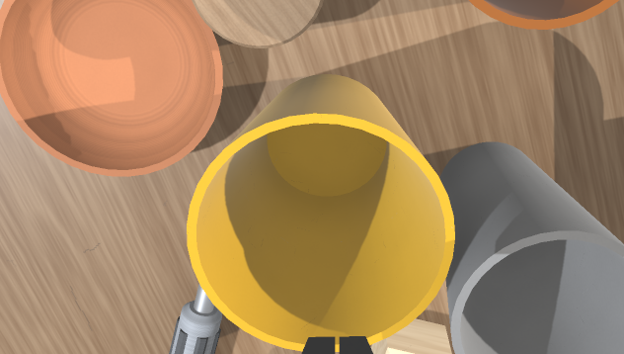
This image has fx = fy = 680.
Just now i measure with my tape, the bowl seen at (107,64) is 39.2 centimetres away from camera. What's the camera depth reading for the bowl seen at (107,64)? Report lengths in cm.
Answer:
39.2
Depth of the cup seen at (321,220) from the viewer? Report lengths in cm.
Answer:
39.5
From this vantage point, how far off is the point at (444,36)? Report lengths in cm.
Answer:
38.3
